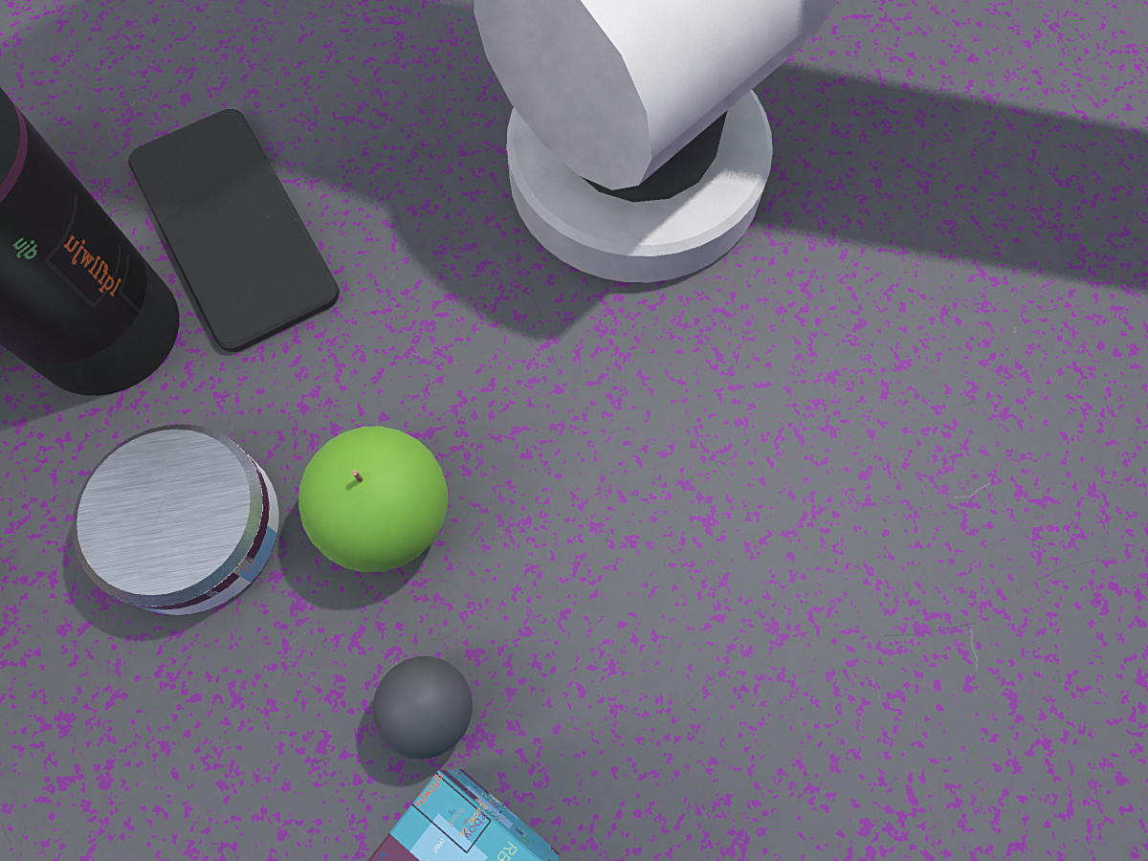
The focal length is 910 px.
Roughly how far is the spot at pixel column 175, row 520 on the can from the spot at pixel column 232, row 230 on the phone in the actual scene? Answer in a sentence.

I'd say 6.7 in.

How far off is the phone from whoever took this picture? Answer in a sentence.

It's 19.4 in away.

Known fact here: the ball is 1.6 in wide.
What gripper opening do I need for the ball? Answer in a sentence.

The stated value is 1.6 in.

